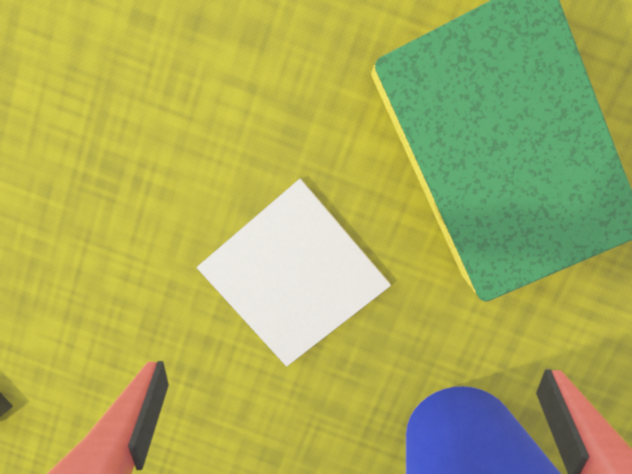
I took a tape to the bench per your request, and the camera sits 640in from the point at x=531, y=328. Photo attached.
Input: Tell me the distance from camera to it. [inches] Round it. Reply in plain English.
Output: 640in can't be right. It looks like about 10in.
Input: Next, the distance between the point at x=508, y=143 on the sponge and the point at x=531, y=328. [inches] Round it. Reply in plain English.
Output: Somewhere around 4in.
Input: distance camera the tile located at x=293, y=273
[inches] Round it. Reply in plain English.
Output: 9in, roughly.
